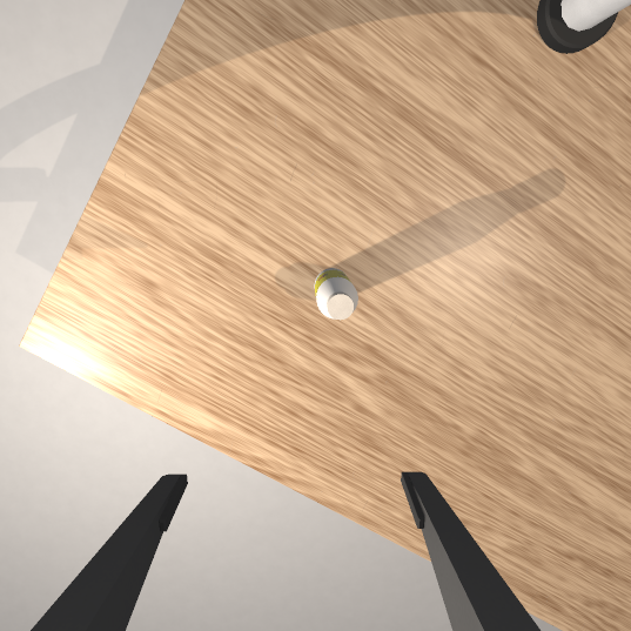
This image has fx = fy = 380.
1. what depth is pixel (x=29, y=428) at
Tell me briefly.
Roughly 162 centimeters from the viewpoint.
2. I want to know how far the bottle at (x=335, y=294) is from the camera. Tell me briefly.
Estimated at 43.4 centimeters.
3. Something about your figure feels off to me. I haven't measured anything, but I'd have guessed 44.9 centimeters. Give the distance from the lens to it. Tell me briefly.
Roughly 43.4 centimeters from the viewpoint.
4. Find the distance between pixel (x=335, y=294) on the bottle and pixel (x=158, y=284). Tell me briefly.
I'd say 27.3 centimeters.
